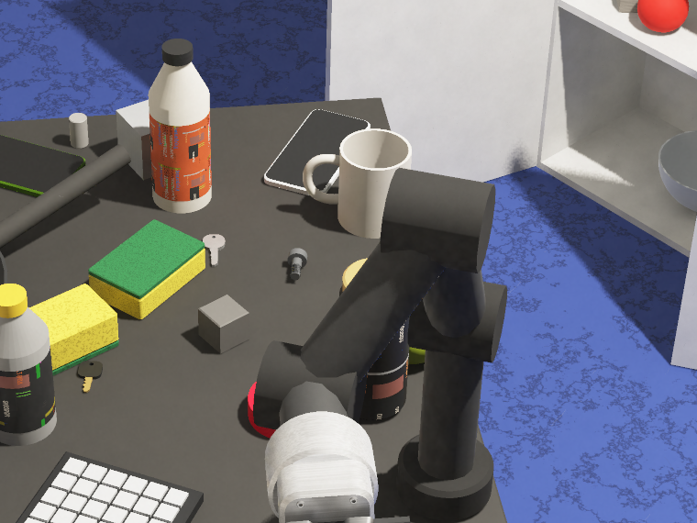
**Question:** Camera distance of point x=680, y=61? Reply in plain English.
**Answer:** Seen from the camera, point x=680, y=61 lies at a depth of 2.8 meters.

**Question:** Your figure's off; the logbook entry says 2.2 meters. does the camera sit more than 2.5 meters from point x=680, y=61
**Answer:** No

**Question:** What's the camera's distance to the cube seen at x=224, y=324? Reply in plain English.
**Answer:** The camera depth at the cube seen at x=224, y=324 is 1.4 meters.

